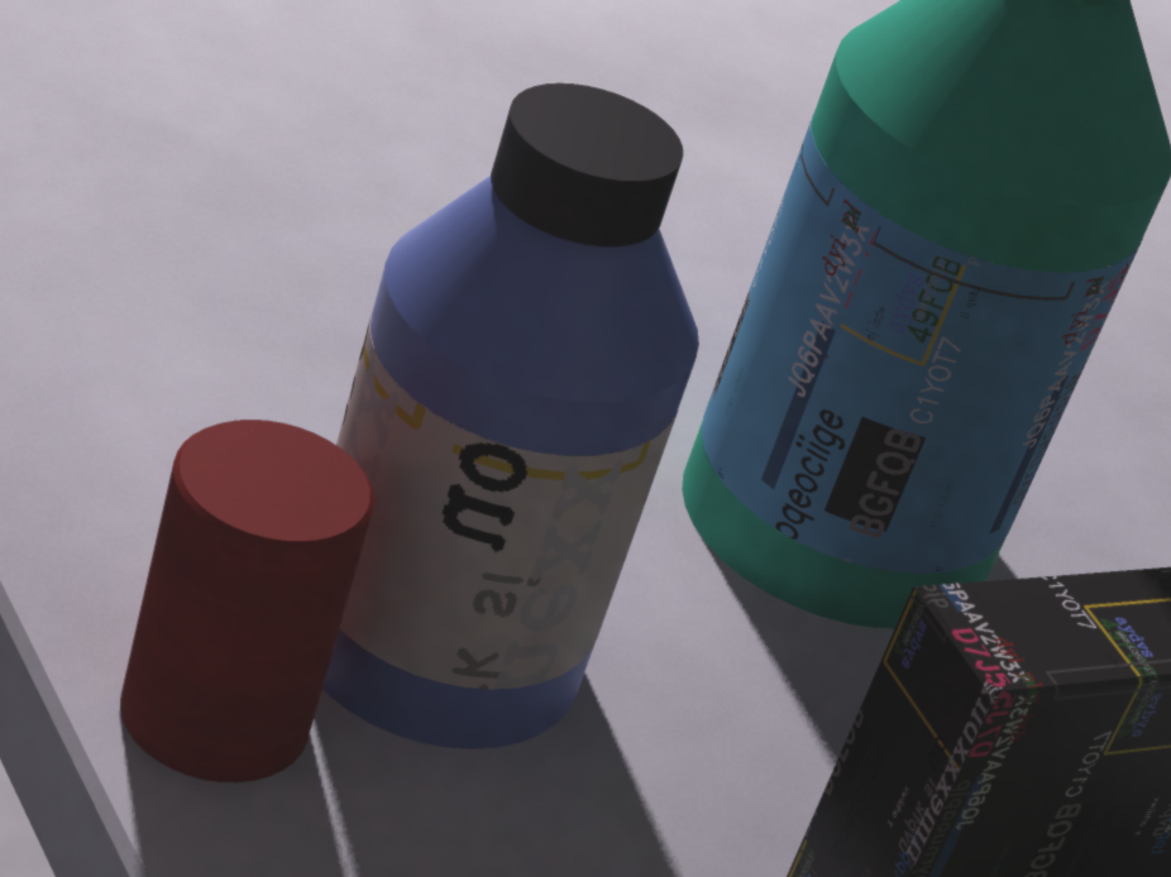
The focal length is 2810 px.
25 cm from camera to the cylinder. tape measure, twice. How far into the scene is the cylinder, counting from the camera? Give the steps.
Distance from the camera ~ 25.0 cm (as stated)
There's nothing to calculate: the depth is 25.0 cm.
